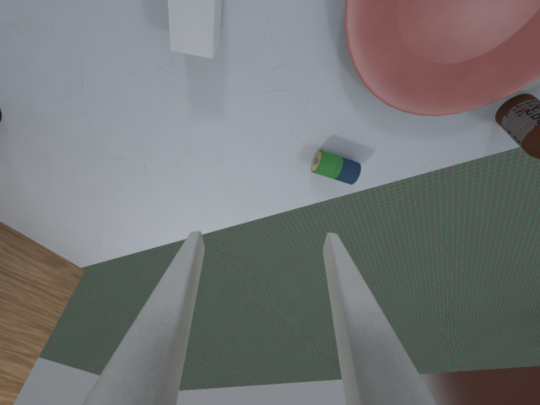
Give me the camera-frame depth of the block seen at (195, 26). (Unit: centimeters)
Depth: 25.3 centimetres.
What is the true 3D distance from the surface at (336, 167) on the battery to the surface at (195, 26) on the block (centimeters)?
Just about 23.1 centimetres.
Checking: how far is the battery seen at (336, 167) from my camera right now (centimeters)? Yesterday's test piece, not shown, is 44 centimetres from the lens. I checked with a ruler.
I'd say 38.4 centimetres.
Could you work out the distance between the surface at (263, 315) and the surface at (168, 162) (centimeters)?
I get 228.5 centimetres.
